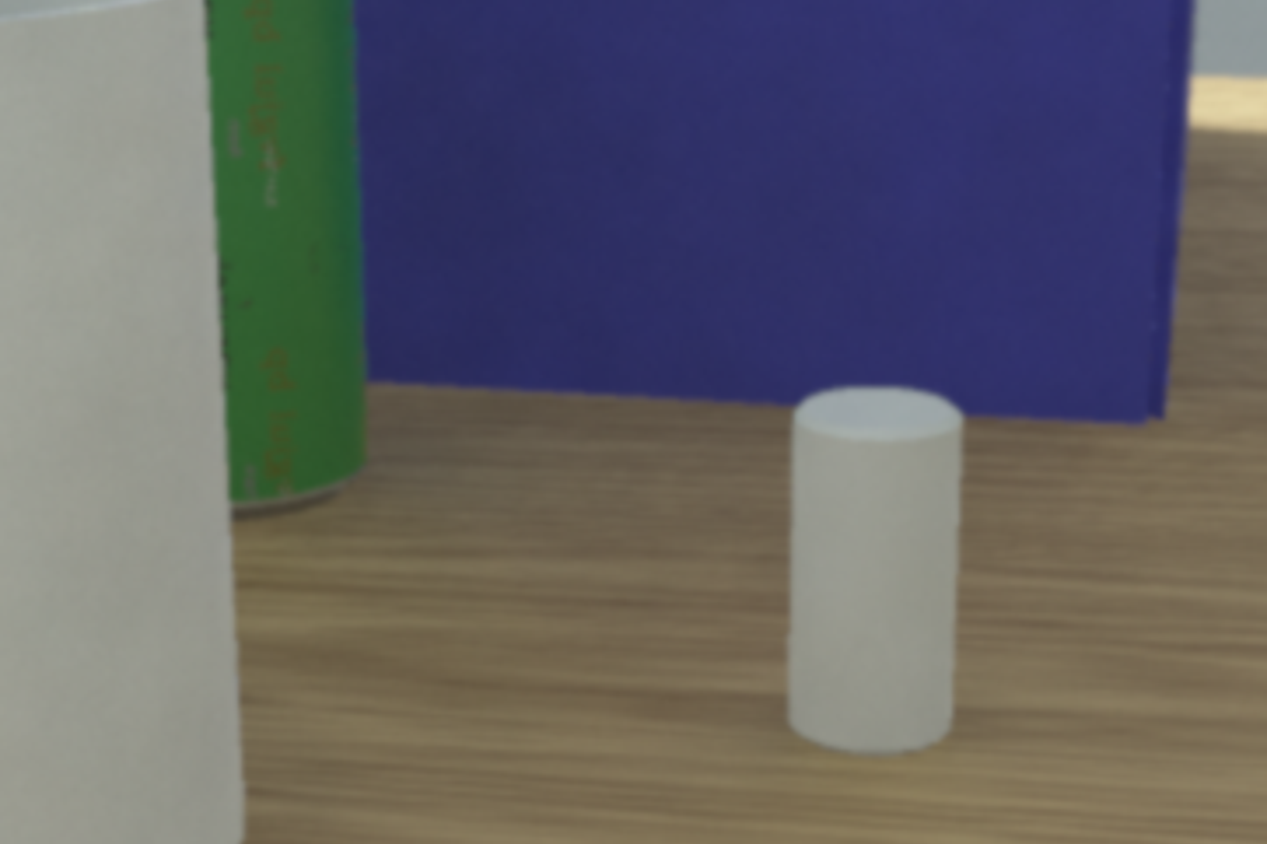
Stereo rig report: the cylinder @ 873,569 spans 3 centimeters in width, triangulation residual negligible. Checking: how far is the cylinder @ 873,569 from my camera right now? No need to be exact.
49 centimeters.

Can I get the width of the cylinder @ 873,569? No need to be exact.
3 centimeters.

